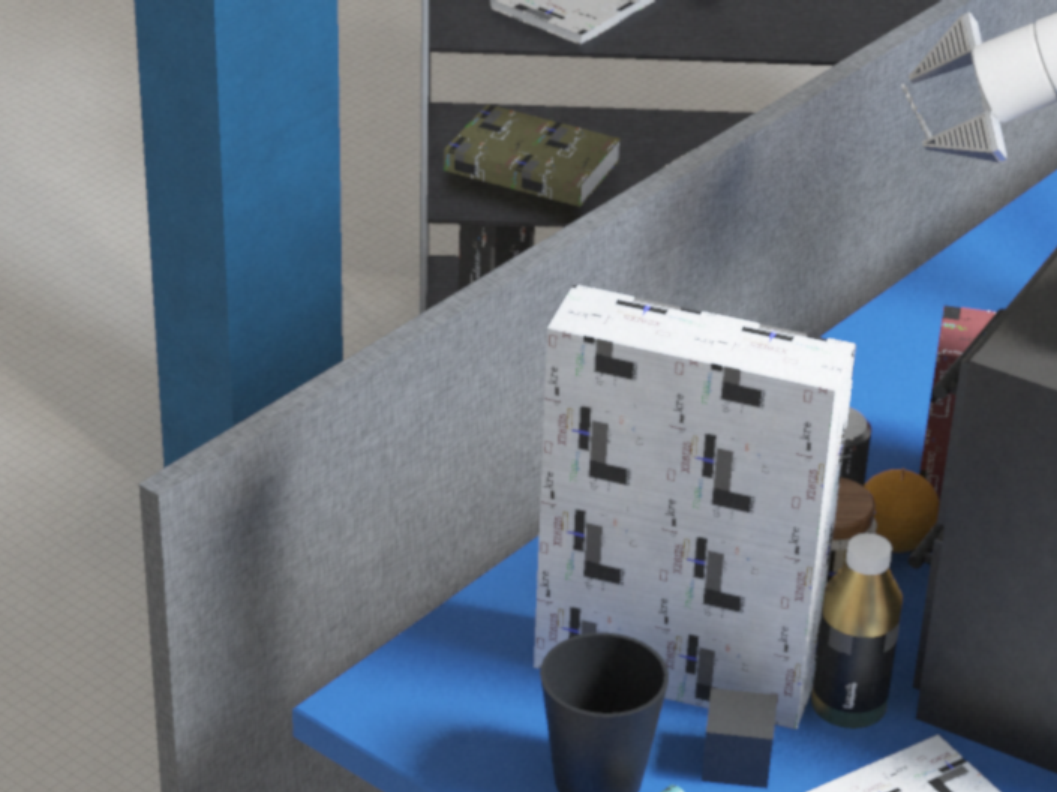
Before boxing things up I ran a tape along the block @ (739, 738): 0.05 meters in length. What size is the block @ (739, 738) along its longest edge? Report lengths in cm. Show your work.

Actual size ~ 5.0 cm (as stated)
No estimate is needed, so the answer is 5.0 cm.
